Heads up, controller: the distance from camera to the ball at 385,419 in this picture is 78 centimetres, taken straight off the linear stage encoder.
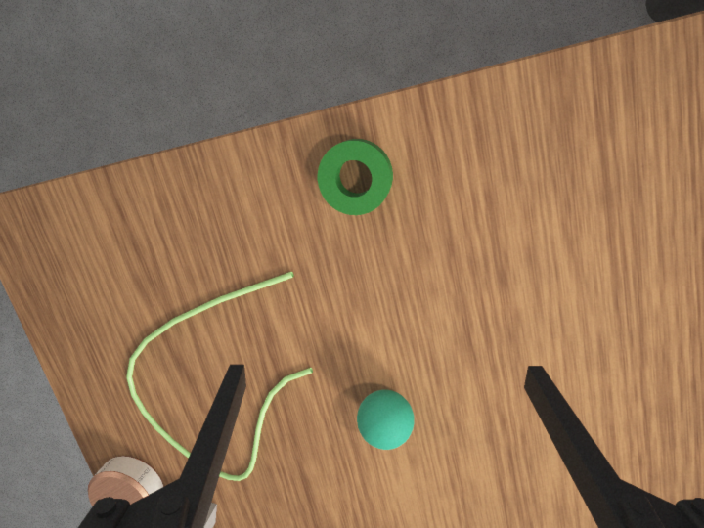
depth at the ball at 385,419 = 78 centimetres
